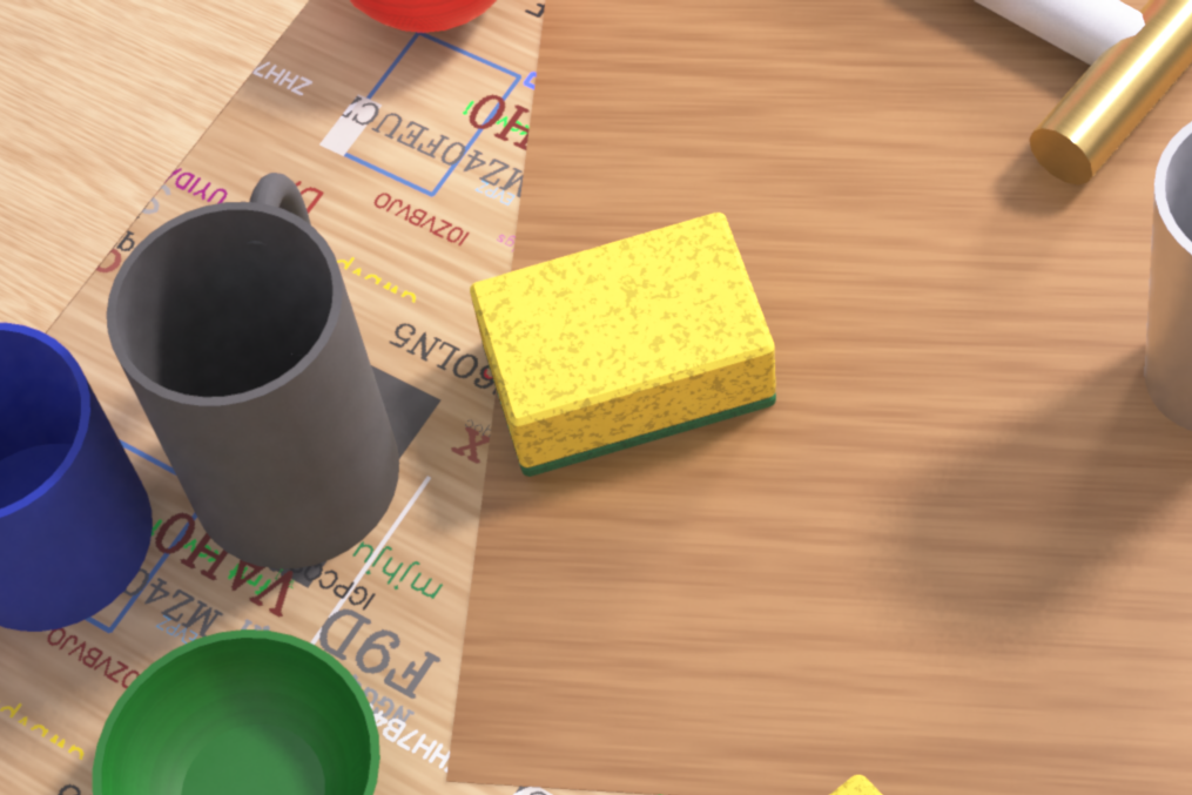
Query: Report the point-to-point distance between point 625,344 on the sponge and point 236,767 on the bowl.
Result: 0.19 m
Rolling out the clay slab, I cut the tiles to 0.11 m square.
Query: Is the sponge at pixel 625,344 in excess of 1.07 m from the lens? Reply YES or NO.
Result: NO
